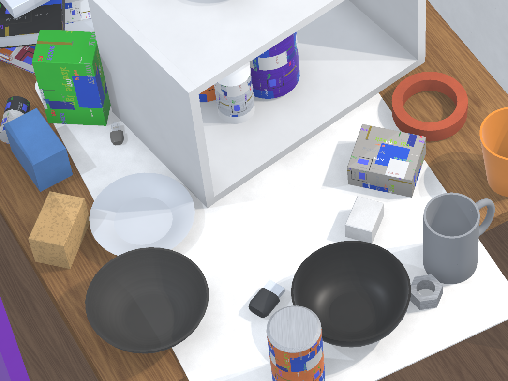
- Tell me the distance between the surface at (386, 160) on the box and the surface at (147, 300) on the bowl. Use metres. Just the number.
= 0.37
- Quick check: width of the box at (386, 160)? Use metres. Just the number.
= 0.09
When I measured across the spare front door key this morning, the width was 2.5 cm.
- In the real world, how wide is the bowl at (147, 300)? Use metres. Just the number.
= 0.16
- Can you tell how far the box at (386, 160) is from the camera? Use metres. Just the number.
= 2.33
